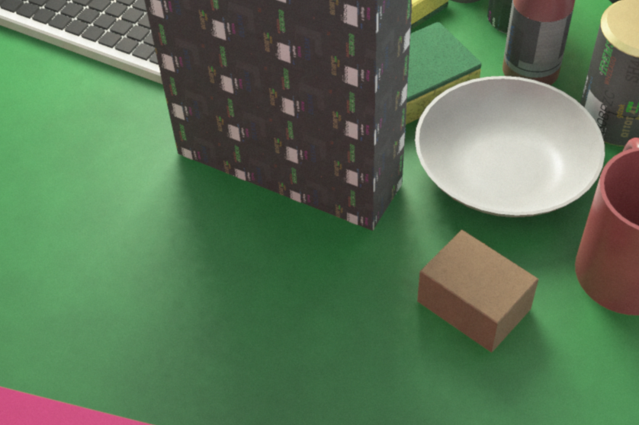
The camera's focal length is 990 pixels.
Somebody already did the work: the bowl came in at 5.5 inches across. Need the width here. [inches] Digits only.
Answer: 5.5
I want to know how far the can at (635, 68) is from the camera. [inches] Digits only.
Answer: 28
